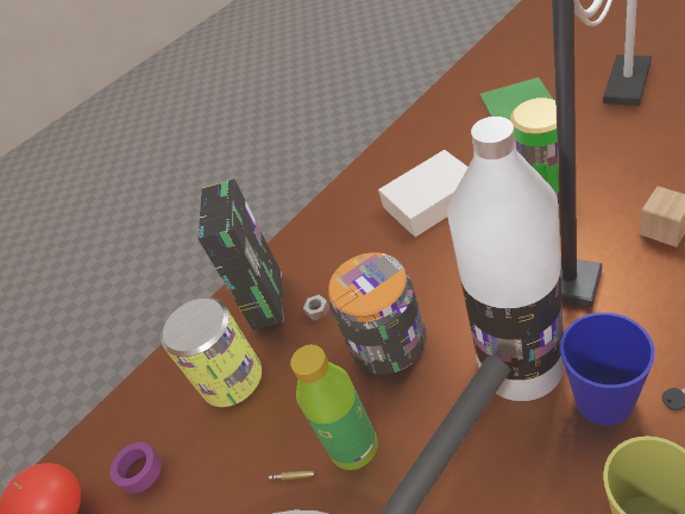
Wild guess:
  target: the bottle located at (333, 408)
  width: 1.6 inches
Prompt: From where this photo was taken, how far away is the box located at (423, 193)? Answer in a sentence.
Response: The box located at (423, 193) sits about 33.7 inches away.

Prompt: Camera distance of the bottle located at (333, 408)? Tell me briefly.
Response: Looks like 22.6 inches.

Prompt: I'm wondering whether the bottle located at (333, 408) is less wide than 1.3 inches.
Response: No

